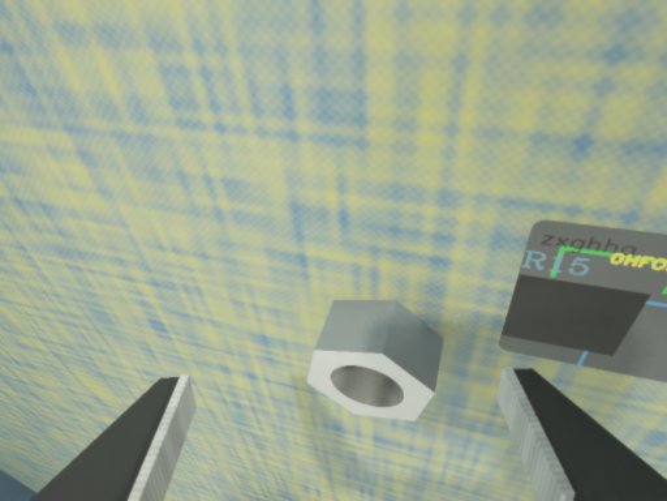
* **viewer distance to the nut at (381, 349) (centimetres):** 13
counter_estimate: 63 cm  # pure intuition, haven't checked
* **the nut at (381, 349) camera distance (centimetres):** 13
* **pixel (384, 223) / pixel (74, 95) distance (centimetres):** 9
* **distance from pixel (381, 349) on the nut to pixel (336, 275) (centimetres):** 3
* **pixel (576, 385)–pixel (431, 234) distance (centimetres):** 8
